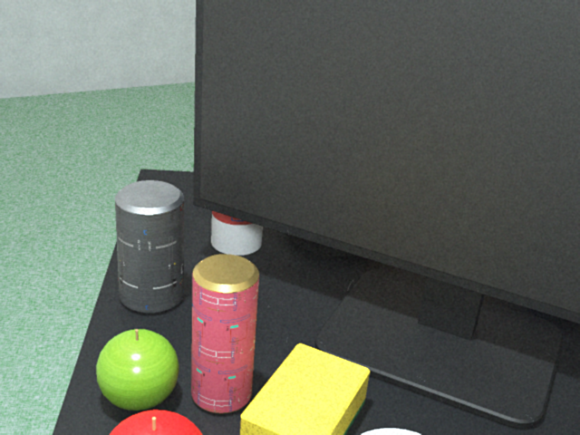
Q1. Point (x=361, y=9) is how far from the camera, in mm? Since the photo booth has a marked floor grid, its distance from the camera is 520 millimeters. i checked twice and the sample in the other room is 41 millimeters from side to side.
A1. 520 millimeters

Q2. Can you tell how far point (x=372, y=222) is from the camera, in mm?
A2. about 587 millimeters

